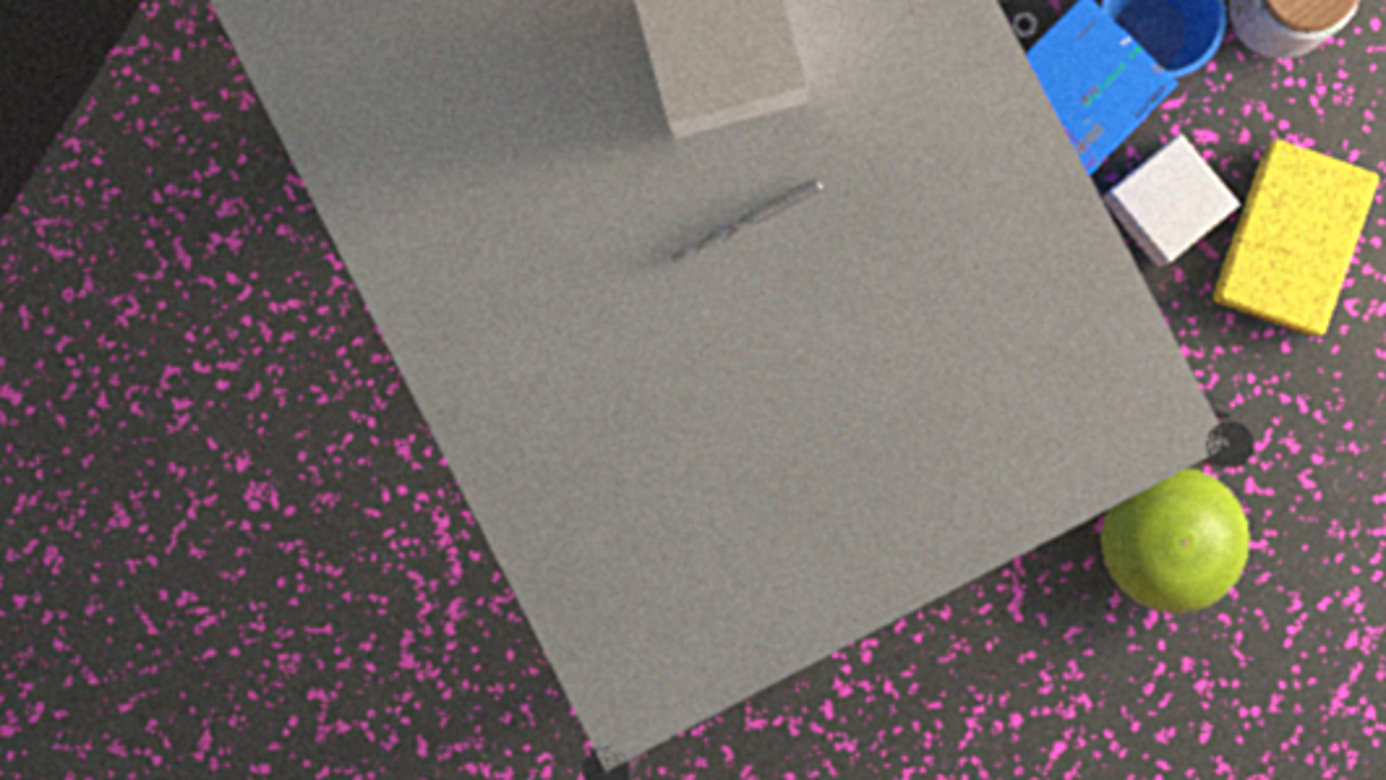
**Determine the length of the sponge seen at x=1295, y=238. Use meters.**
0.1

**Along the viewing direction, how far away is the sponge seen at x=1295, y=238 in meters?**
1.65

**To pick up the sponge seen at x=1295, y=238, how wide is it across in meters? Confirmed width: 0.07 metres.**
0.07

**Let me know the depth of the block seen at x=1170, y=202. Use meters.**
1.75

